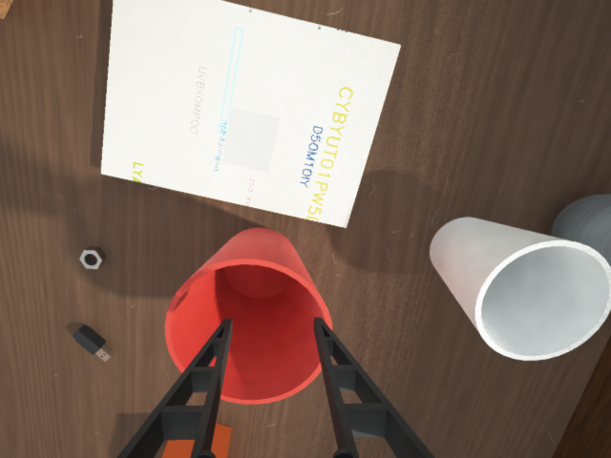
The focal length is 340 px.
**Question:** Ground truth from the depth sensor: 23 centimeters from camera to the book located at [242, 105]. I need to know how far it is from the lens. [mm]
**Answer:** It's 230 millimeters, as stated.

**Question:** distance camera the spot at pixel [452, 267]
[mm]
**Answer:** The camera is 237 millimeters from the spot at pixel [452, 267].

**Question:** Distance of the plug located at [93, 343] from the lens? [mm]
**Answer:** 277 millimeters.

